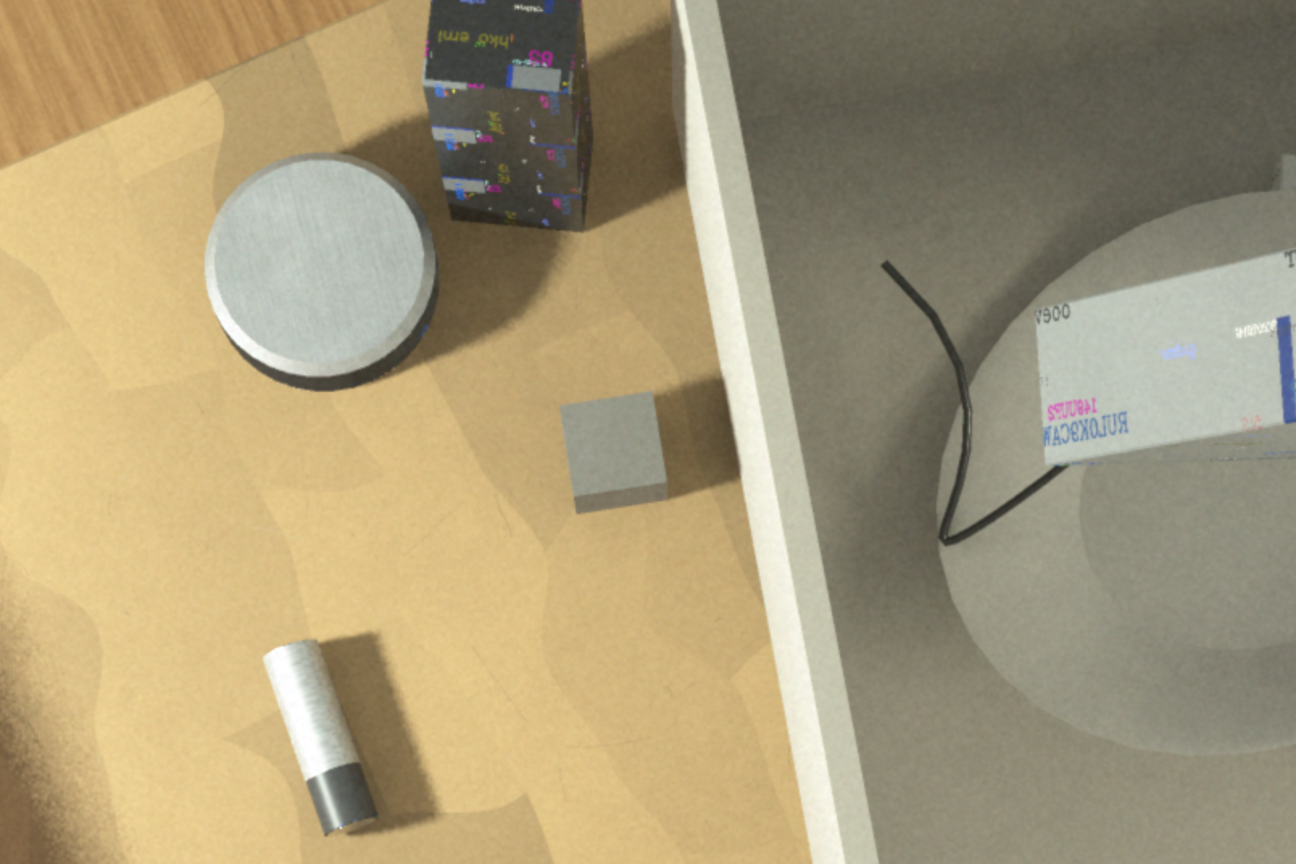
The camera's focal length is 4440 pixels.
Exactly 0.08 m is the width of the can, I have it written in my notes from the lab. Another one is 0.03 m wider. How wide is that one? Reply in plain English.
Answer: It works out to 0.11 m.
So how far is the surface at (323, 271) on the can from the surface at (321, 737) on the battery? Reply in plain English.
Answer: The segment joining the surface at (323, 271) on the can and the surface at (321, 737) on the battery has a length of 0.16 m.
